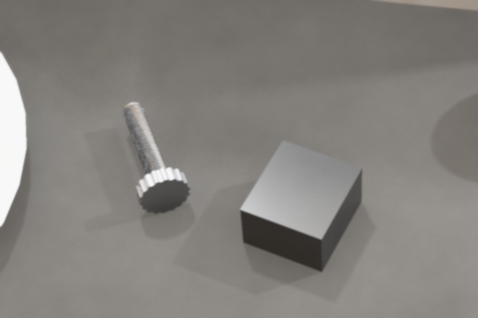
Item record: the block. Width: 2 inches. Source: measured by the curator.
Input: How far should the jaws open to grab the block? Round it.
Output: 2 inches
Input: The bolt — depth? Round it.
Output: Around 30 inches
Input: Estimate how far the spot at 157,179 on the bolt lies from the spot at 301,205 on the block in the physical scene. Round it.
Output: Around 3 inches
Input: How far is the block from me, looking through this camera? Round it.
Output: Around 29 inches
